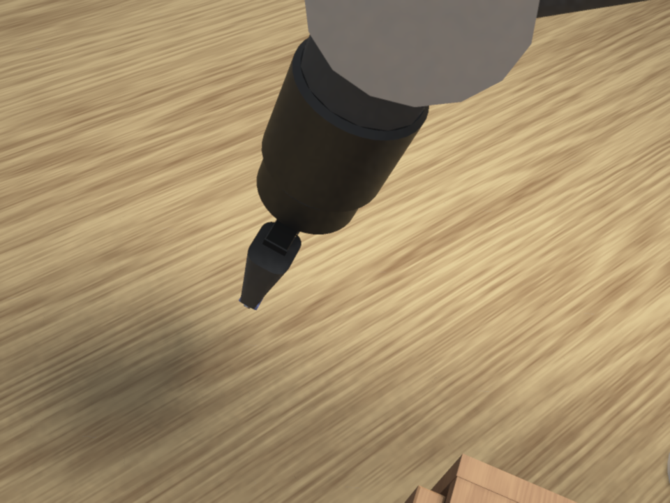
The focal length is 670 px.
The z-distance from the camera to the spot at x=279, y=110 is 32.4 cm.
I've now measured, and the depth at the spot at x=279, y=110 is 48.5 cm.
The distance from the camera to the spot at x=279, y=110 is 48.5 cm.
